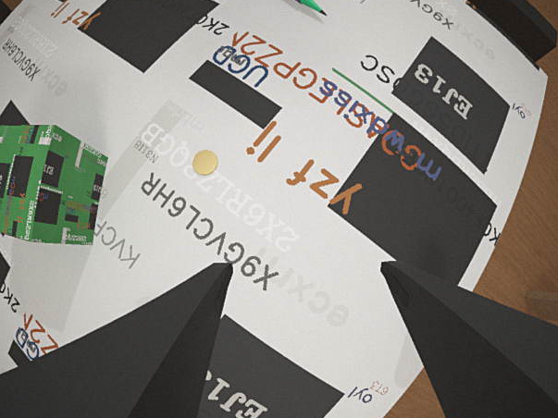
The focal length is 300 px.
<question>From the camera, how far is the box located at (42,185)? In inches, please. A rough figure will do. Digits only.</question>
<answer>6</answer>
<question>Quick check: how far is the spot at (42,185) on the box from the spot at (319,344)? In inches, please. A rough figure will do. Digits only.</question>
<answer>10</answer>
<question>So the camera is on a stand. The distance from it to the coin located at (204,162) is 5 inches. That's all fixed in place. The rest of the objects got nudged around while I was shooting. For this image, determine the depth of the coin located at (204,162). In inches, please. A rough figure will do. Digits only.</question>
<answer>5</answer>
